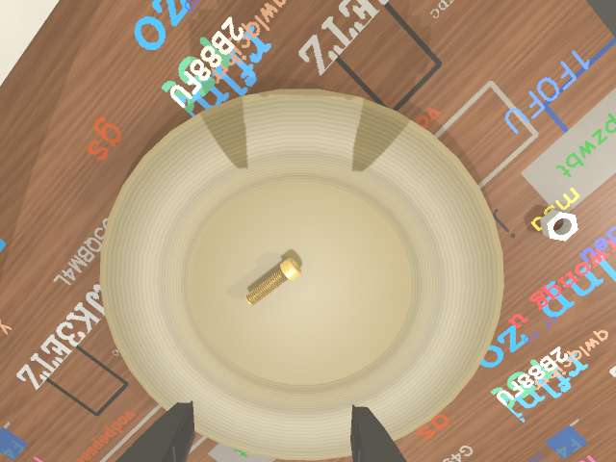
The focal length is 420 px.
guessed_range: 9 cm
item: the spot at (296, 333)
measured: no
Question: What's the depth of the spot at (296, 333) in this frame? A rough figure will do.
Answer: 27 cm

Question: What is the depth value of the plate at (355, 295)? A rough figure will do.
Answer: 26 cm

